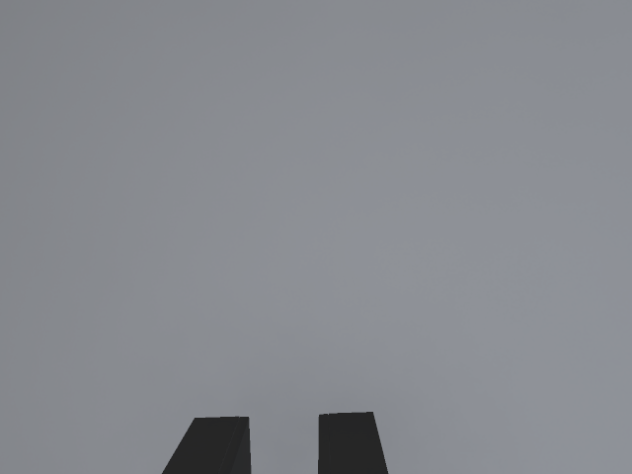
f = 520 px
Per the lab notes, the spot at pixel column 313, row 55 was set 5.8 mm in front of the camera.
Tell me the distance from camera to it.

Roughly 144 mm. The 5.8 mm figure must have the wrong number or unit.

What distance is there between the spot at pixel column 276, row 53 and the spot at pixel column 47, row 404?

114 mm

